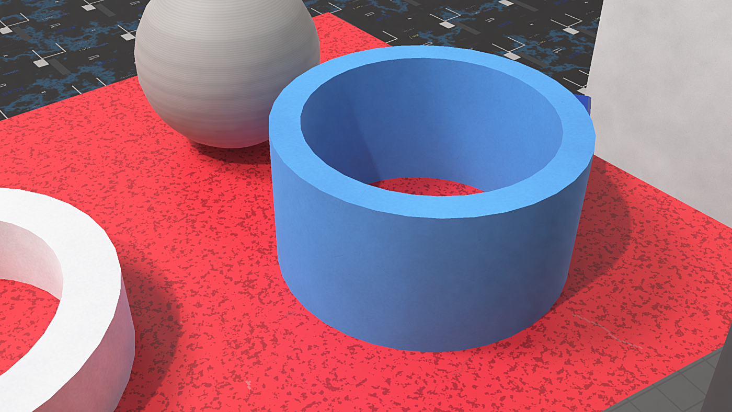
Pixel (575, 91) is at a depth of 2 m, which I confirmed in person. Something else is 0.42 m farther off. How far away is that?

That comes to 2.42 m.

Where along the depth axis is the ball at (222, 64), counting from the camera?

The camera is 0.274 m from the ball at (222, 64).

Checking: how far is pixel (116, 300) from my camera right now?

0.217 m from the camera.

